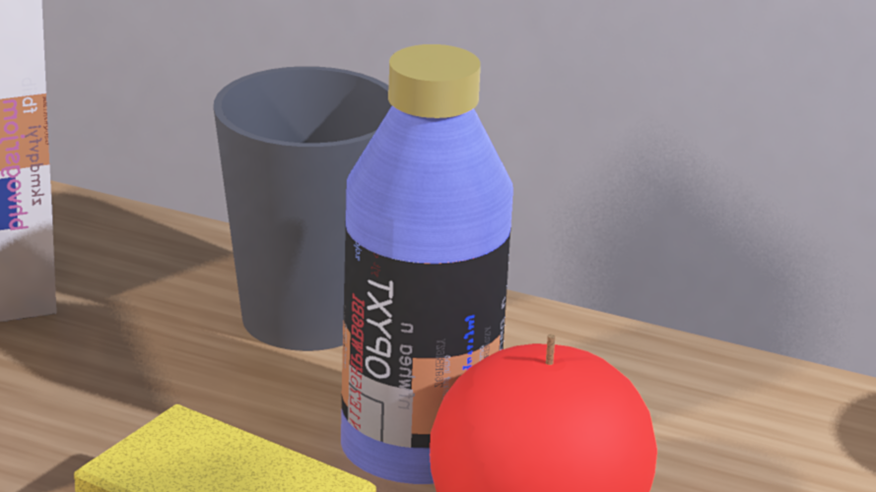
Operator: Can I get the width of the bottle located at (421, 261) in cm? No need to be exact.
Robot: 6 cm.
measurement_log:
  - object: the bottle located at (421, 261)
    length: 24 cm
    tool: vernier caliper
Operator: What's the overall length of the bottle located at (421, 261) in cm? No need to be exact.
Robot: 24 cm.
